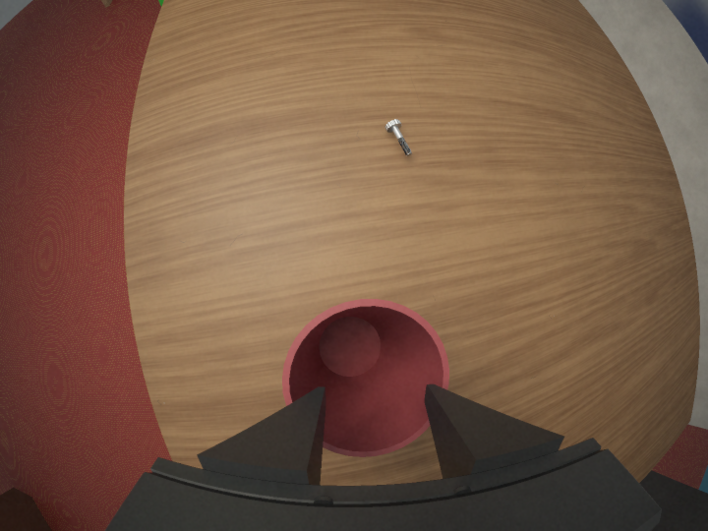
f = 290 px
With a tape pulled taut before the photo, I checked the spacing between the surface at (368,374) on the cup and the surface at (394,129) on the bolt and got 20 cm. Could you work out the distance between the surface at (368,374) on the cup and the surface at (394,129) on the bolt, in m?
0.2 metres

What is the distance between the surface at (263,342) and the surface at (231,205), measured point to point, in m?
roughly 0.112 metres

